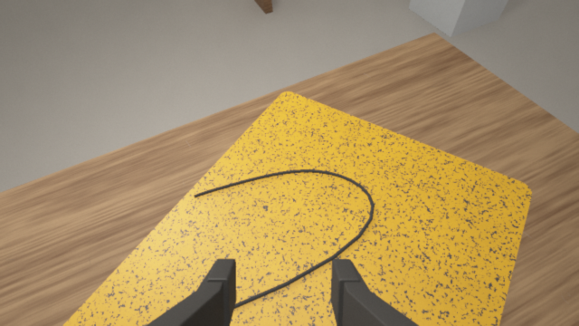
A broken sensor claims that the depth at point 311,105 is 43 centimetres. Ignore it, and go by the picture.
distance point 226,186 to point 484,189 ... 25.9 centimetres
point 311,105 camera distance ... 38.1 centimetres
